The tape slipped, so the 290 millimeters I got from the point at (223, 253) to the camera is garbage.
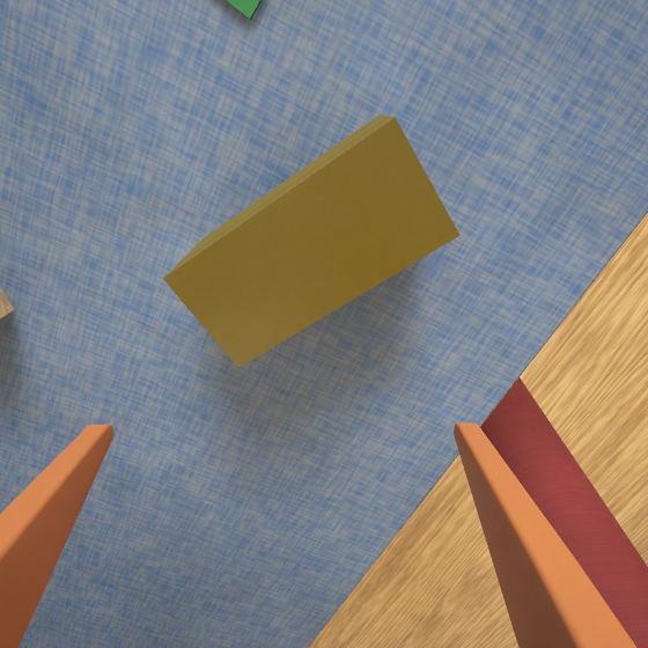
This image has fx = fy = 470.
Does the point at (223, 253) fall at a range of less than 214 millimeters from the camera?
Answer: Yes.
